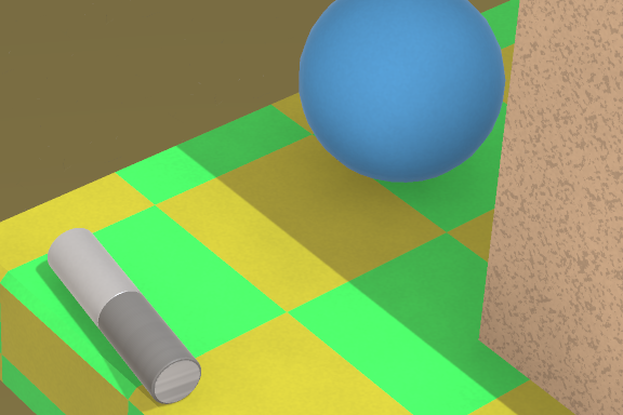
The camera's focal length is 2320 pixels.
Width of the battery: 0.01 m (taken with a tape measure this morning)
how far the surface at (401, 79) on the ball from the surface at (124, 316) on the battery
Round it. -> about 0.07 m
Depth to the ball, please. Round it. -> about 0.46 m
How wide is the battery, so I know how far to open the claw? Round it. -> 0.01 m
